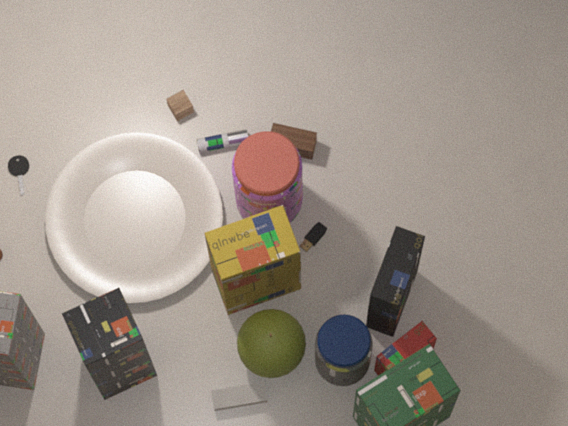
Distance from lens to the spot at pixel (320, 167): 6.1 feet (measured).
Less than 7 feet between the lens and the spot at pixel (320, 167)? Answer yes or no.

Yes.

